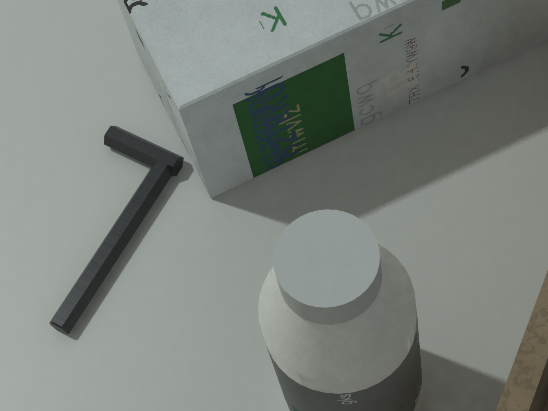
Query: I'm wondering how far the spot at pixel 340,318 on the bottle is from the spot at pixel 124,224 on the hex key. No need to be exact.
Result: 15cm
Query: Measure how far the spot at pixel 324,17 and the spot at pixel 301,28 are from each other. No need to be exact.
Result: 1cm
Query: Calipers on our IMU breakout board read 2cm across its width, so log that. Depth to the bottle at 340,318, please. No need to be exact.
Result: 41cm
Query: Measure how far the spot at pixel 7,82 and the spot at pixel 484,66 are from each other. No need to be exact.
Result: 19cm
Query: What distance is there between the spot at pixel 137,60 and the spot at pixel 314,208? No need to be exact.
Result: 10cm
